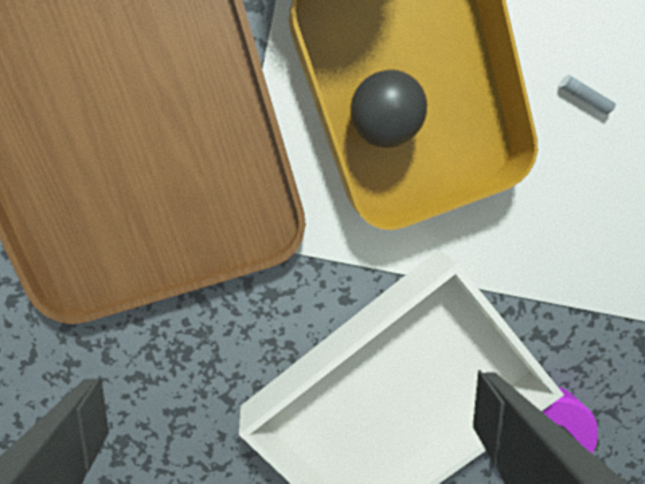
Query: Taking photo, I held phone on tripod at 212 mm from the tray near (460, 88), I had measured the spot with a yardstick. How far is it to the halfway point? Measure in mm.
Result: That would be 106 mm.
